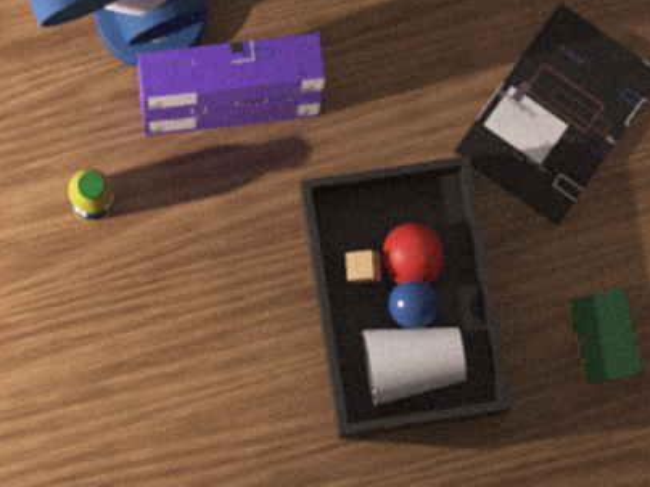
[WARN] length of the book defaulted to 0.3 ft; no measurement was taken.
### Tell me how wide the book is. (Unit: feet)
0.5 ft

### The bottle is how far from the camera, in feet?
16.1 ft

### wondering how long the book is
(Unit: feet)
0.7 ft

